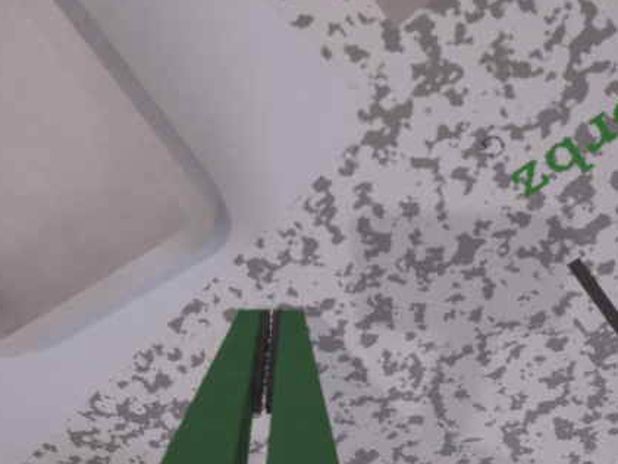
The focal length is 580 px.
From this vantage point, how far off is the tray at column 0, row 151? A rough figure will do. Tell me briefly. Around 0.16 meters.
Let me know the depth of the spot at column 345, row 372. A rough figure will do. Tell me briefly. Close to 0.2 meters.
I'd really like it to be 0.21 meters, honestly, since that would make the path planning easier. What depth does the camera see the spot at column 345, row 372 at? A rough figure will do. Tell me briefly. 0.2 meters, roughly.
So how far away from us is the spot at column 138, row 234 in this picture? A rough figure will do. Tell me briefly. It's 0.17 meters away.
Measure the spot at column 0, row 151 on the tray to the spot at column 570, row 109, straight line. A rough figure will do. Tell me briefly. My estimate is 0.16 meters.
